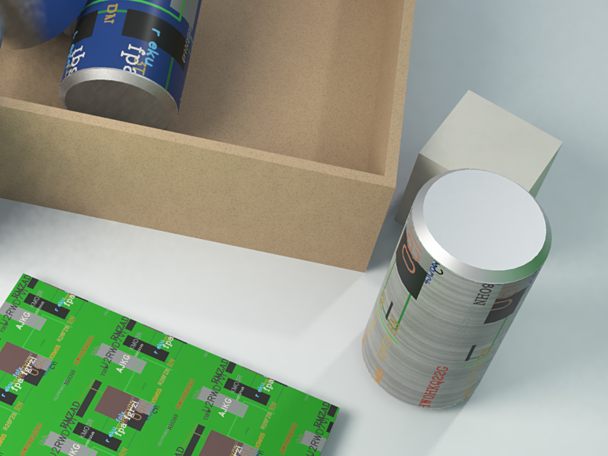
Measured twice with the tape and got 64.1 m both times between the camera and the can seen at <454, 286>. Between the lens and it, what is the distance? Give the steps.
64.1 m can't be right, so I'll go by the picture.
Physical size ≈ 6.4 cm
Endpoints: (391, 260), (514, 317)
Size in pixels = √((514 − 391)² + (317 − 260)²) = 136 px
Focal length ≈ 1350 px
Depth = focal length × physical size ÷ size in pixels = 1350 × 6.4 ÷ 136 = 63.5 cm
